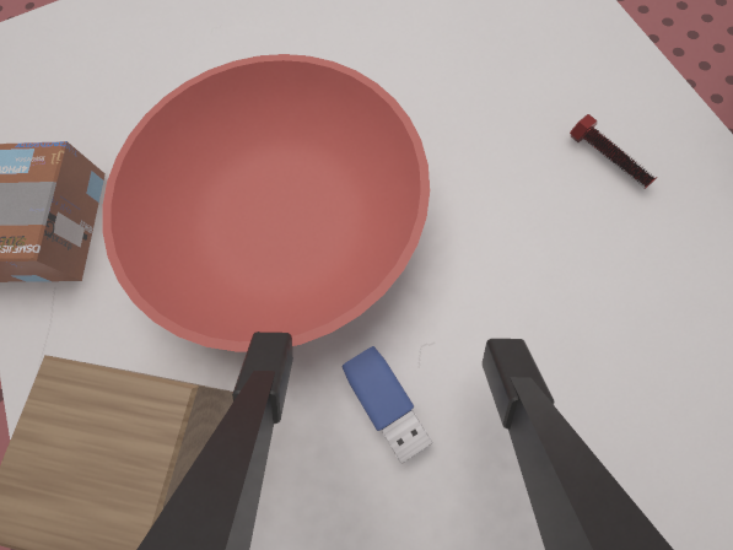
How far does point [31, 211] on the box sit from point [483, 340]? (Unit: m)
0.166

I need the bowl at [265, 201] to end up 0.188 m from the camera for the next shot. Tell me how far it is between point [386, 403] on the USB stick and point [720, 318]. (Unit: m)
0.119

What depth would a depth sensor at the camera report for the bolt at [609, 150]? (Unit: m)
0.17

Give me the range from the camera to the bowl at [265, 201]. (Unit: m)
0.176

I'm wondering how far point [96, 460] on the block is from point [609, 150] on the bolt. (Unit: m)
0.194

